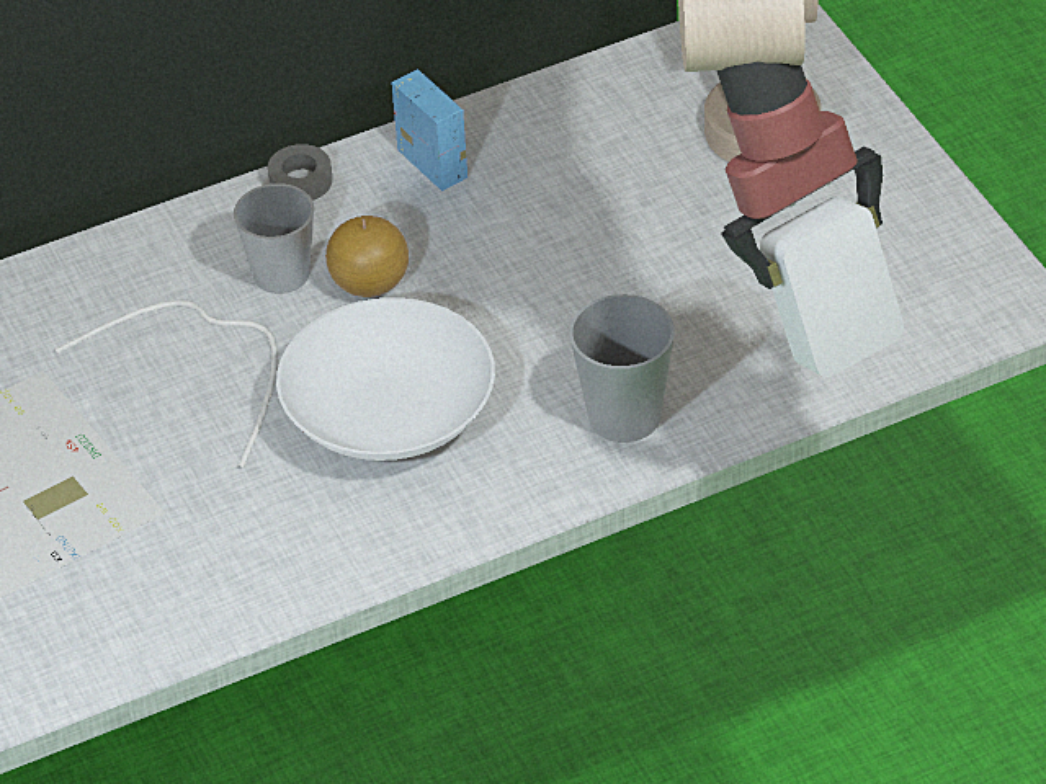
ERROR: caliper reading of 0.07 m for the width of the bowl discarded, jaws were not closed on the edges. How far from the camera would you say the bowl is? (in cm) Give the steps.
Physical span ≈ 18.4 cm
Edges: (277, 378), (492, 378)
Span in pixels = 492 − 277 = 215 px
Focal length ≈ 3820 px
Distance = focal length × physical span / span in pixels = 3820 × 18.4 / 215 = 326.9 cm
